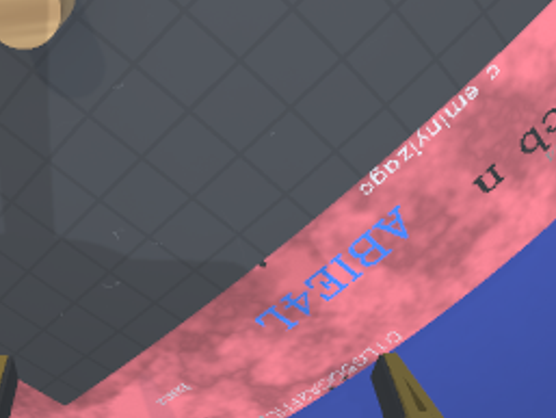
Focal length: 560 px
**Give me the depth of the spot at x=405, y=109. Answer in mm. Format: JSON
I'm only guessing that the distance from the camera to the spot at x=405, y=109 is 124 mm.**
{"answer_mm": 182}

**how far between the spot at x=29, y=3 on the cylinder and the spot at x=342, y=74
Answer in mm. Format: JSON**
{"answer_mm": 97}

